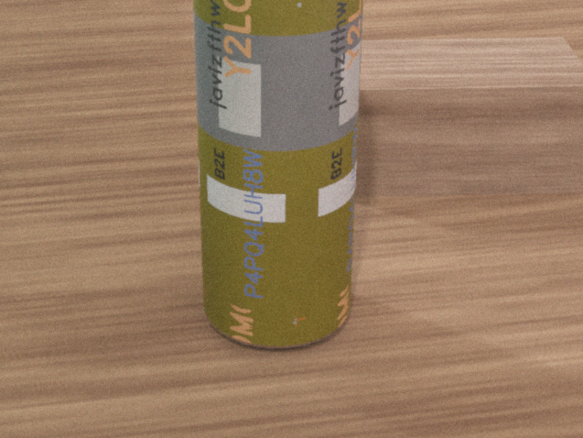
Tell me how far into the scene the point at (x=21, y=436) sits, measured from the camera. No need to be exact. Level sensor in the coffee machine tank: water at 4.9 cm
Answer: Close to 35 cm.
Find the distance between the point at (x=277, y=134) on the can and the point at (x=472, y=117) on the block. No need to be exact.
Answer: Around 15 cm, point to point.
